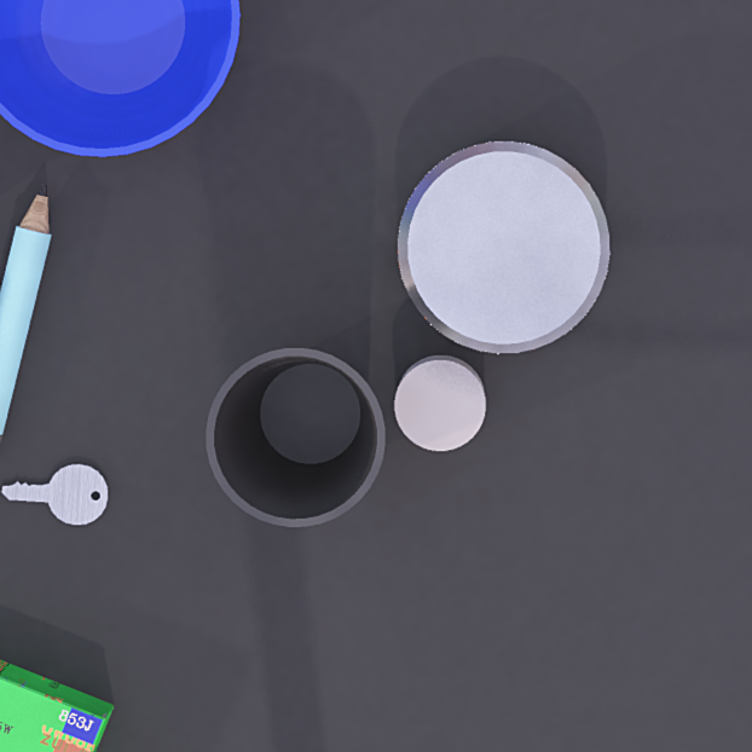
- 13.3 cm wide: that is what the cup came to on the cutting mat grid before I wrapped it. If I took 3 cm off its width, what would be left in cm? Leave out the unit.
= 10.3
